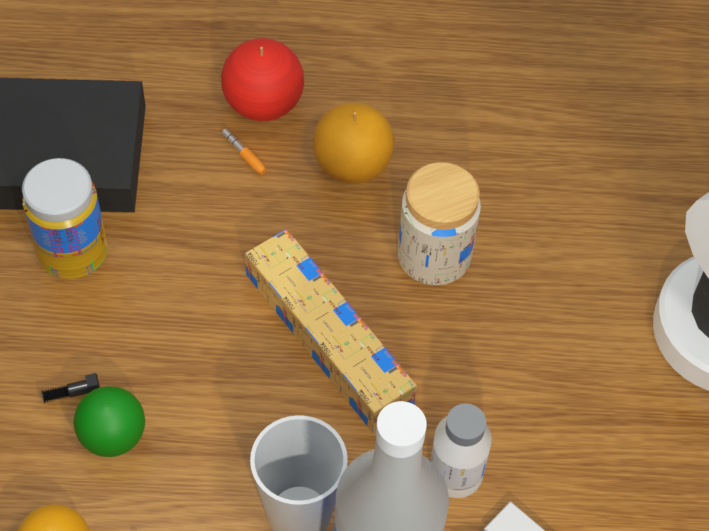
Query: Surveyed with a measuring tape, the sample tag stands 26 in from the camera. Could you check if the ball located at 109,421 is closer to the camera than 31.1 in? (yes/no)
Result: No
